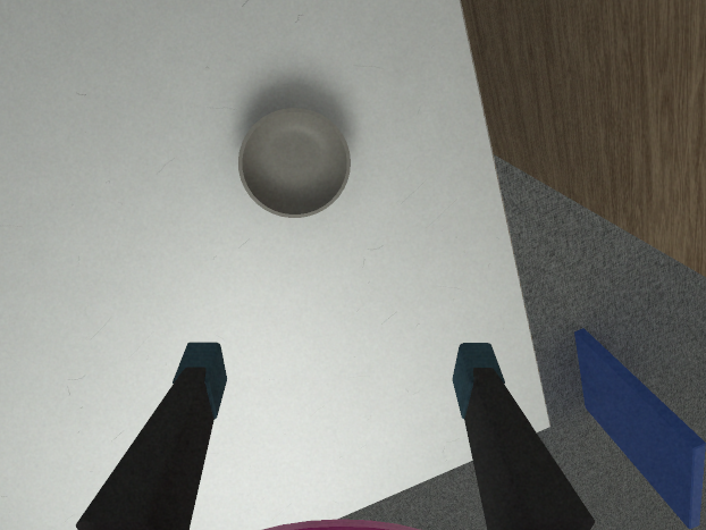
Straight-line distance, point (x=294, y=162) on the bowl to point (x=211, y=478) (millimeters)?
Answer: 380 mm
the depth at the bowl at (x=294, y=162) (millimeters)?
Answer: 370 mm
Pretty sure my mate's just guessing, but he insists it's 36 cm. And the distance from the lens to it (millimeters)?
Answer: 370 mm
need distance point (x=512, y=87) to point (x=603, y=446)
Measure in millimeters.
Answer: 2021 mm
